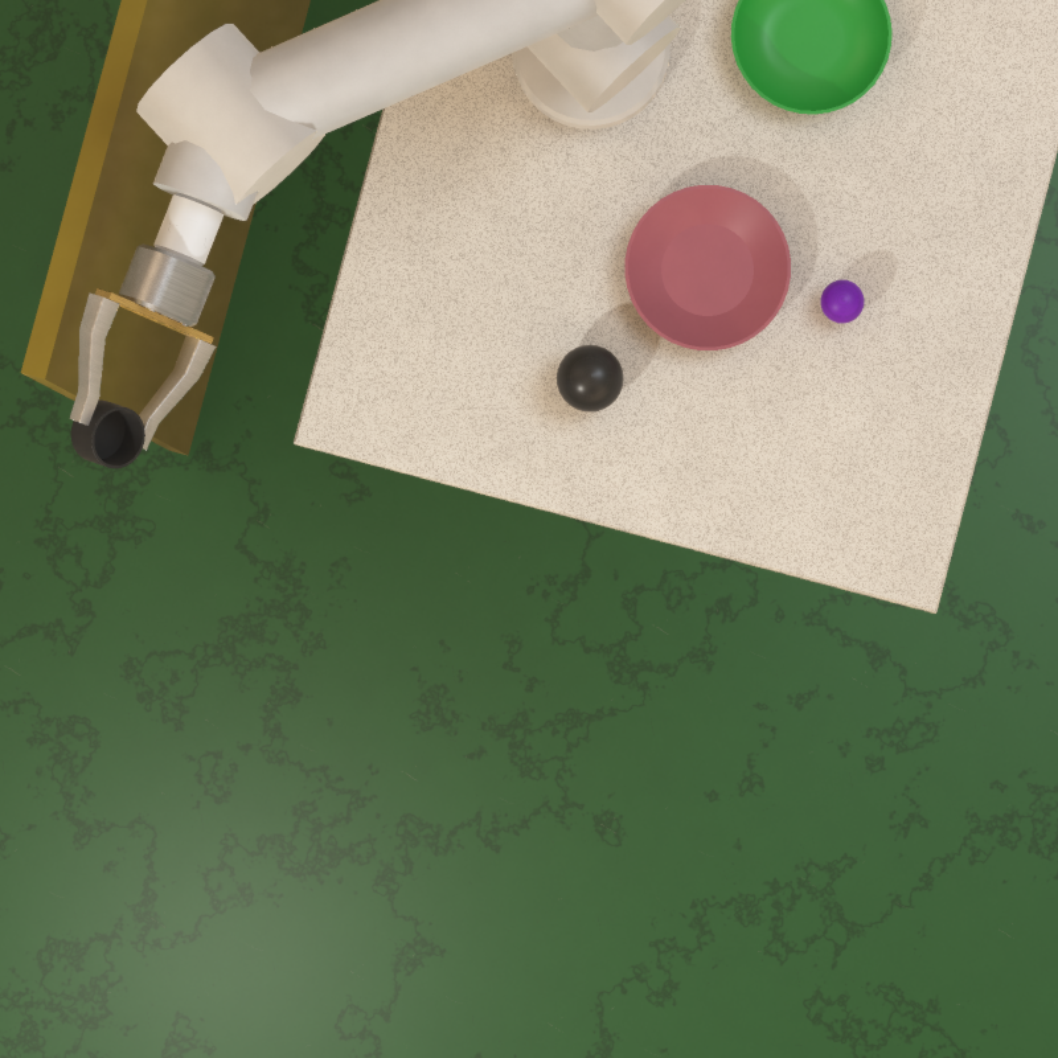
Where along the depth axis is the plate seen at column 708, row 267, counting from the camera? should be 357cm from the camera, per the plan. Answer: Approximately 389cm.
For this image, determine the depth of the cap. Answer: Approximately 360cm.
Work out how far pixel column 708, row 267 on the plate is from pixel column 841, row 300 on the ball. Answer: Approximately 12cm.
